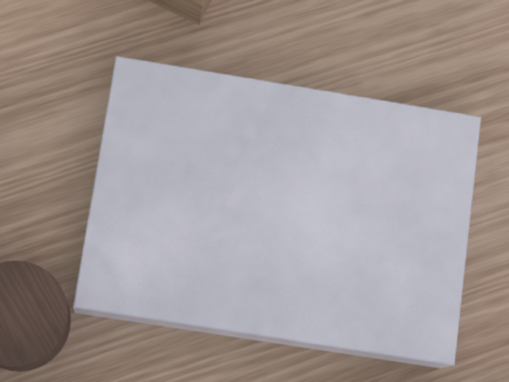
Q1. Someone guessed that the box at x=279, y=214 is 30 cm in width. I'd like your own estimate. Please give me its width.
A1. ~14 cm.

